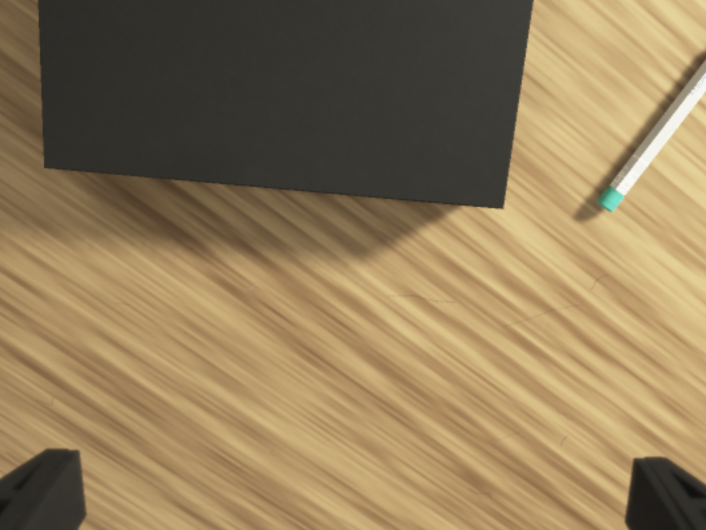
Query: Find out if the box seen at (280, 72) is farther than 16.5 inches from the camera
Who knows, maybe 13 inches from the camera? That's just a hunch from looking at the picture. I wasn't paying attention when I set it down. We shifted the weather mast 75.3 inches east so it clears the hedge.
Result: No.
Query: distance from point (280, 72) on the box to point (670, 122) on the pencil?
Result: Approx. 6.5 inches.
